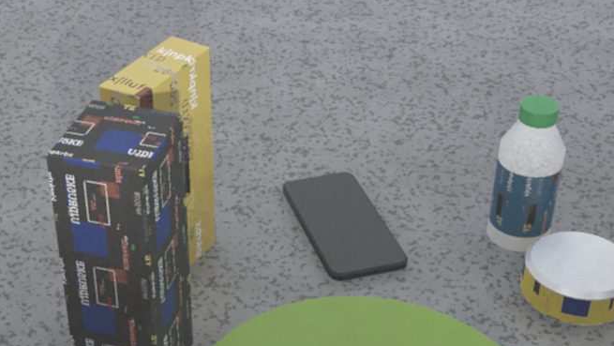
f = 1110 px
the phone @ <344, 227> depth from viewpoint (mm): 966
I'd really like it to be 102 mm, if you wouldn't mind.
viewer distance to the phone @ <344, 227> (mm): 966
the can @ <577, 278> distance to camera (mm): 873
